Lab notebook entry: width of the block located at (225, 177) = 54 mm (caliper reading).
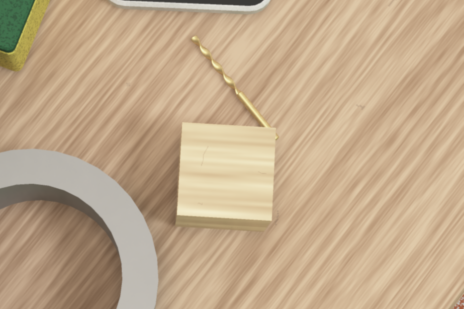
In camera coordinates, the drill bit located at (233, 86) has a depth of 823 mm.
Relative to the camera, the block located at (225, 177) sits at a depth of 763 mm.
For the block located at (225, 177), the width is 54 mm.
